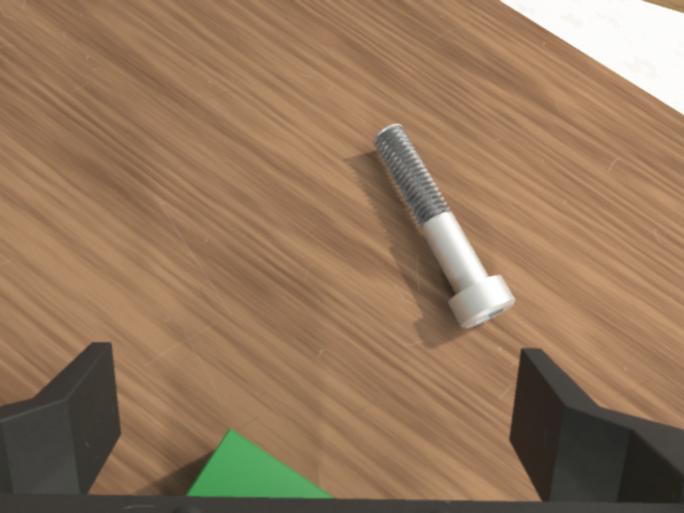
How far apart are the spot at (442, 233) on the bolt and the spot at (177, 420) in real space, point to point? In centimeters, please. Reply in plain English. Around 9.9 centimetres.
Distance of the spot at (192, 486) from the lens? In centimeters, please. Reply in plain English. Around 12.1 centimetres.
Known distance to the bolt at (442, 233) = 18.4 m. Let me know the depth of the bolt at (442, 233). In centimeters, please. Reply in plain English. Roughly 18.4 centimetres. The 18.4 m figure must have the wrong number or unit.
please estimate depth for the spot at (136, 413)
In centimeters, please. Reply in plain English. Somewhere near 15.4 centimetres.
